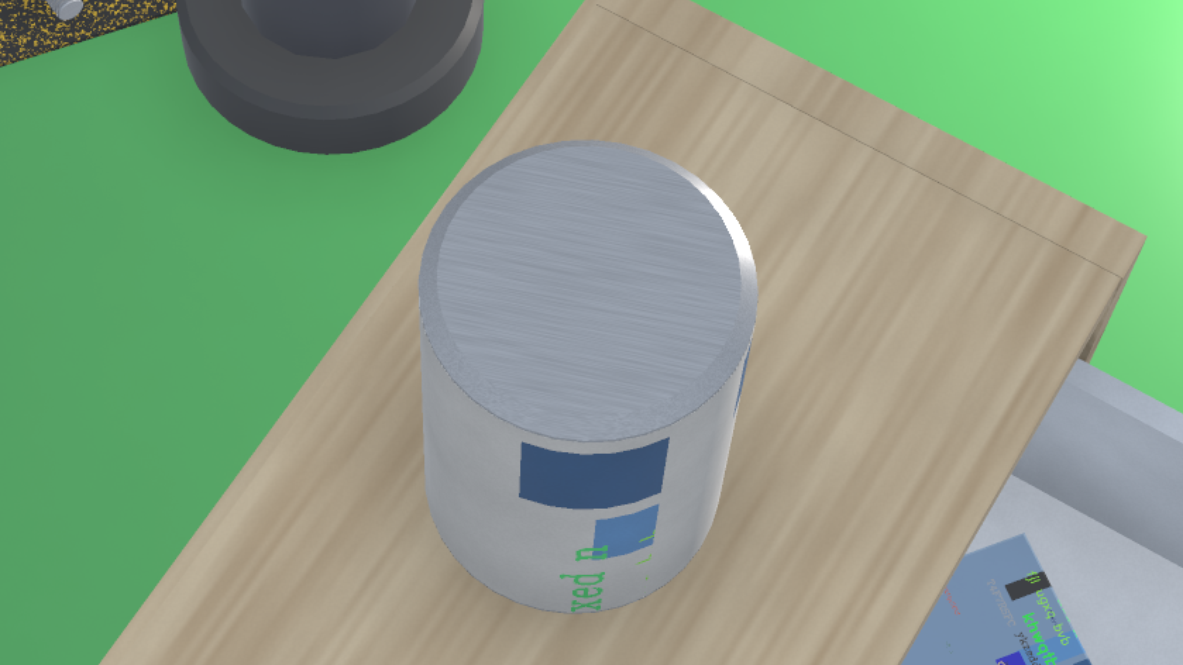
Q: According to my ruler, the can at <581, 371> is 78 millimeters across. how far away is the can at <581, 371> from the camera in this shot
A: About 638 millimeters.
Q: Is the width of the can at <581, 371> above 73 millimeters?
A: Yes.
